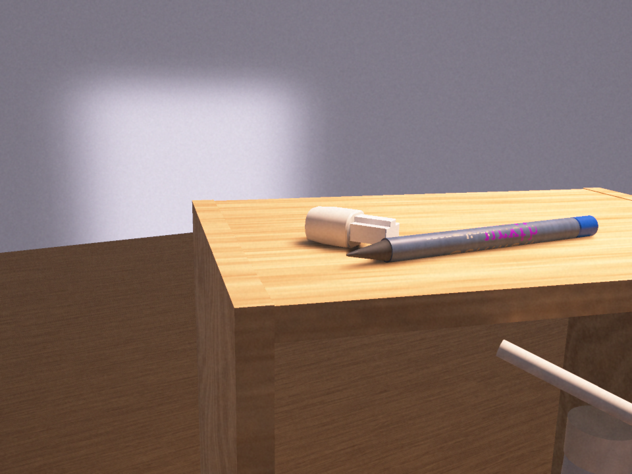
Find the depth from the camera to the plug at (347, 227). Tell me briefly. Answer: Roughly 9.3 inches.
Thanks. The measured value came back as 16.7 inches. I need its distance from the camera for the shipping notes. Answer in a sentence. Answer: That's 16.7 inches.
